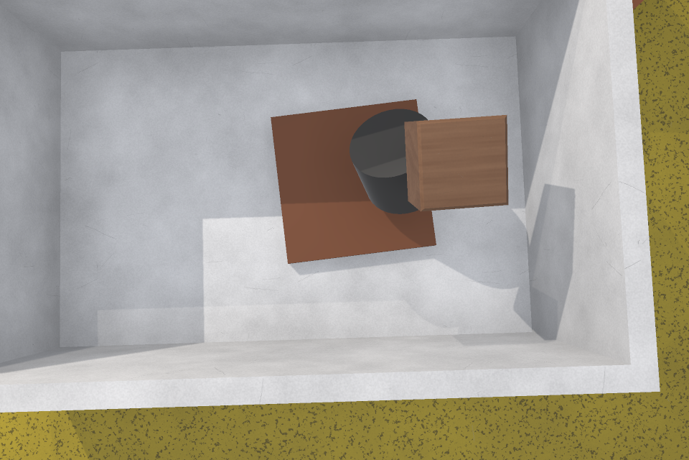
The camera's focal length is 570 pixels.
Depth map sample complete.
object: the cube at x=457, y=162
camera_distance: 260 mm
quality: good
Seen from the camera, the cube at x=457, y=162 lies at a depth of 260 mm.
